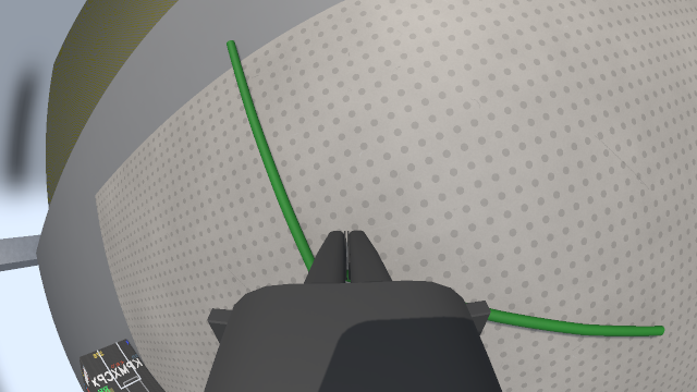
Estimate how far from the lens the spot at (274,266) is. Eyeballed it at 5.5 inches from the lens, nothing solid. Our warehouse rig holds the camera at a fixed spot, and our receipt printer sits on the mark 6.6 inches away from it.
5.7 inches
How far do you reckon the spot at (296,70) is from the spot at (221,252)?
4.4 inches
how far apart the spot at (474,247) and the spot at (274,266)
3.9 inches
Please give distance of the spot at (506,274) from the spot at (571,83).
3.6 inches
